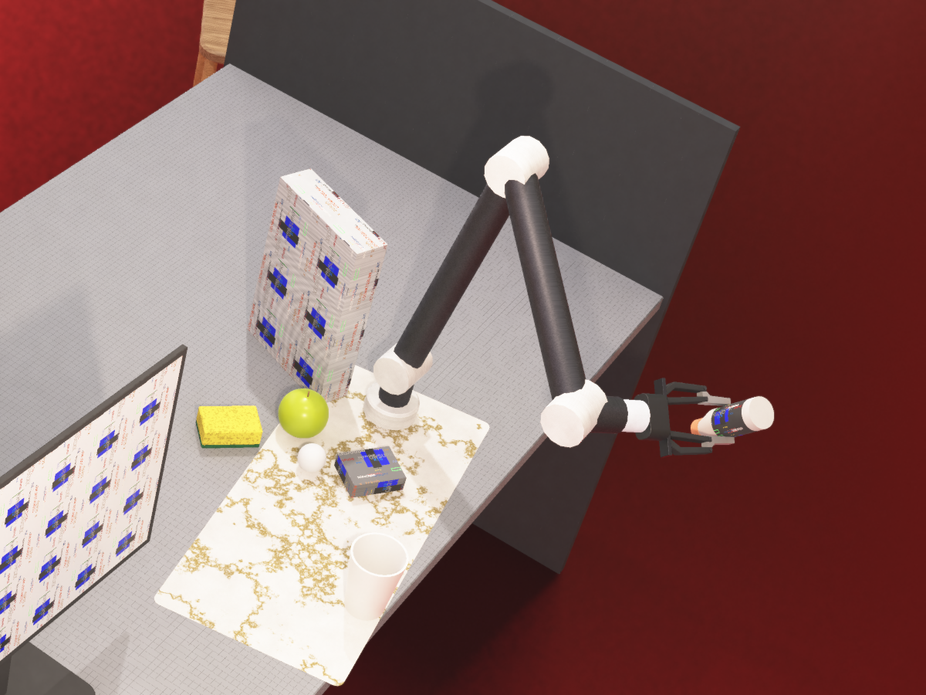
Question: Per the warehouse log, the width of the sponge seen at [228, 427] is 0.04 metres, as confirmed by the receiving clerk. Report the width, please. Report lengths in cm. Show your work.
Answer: Physical size = 4.0 cm, as given
So the width is 4.0 cm.
